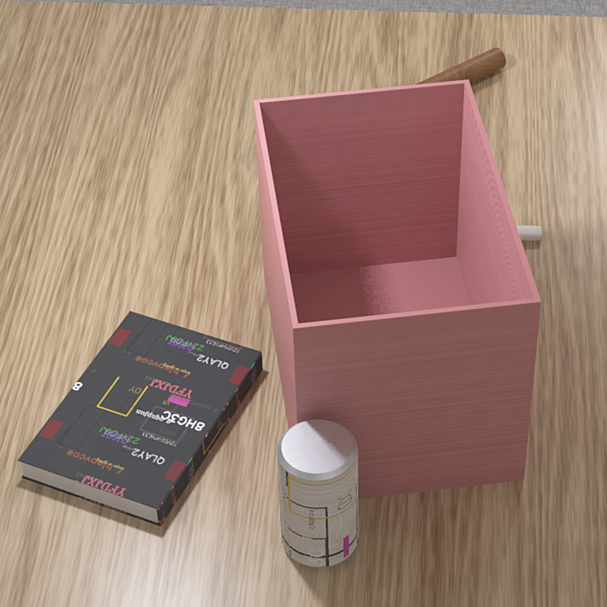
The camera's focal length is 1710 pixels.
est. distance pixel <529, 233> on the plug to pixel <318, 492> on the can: 0.48 m.
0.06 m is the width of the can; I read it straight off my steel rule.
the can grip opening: 0.06 m.
